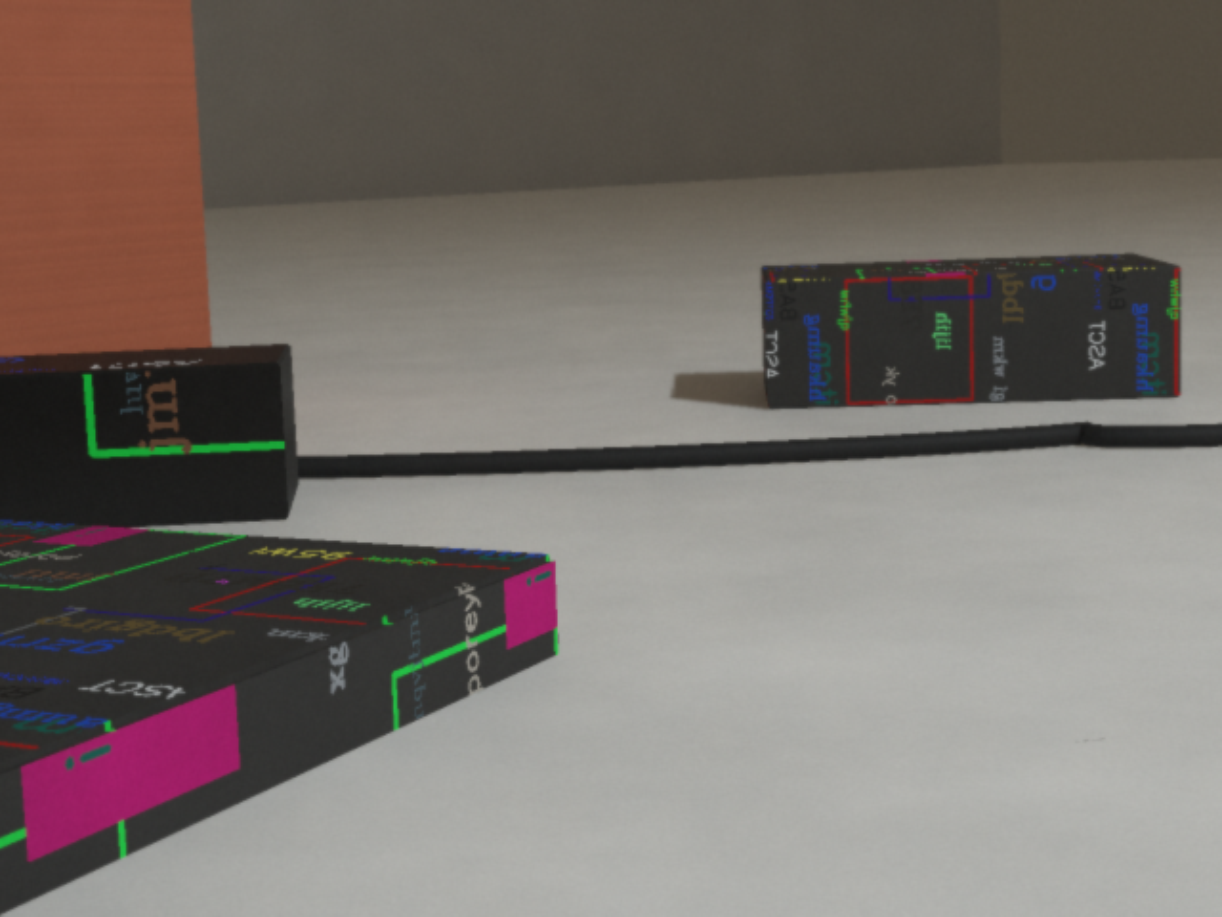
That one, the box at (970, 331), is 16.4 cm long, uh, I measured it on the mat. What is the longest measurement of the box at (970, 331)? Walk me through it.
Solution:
True size ≈ 16.4 cm (your figure)
So the length is 16.4 cm.
